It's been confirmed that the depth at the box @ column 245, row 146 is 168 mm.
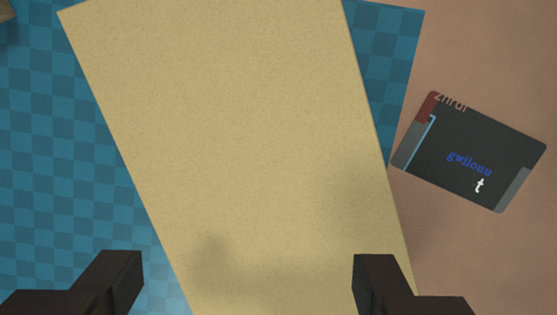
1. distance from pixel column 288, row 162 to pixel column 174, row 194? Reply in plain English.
It comes to 50 mm.
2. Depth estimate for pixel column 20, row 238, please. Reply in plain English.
230 mm.
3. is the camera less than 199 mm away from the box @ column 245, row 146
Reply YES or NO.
YES
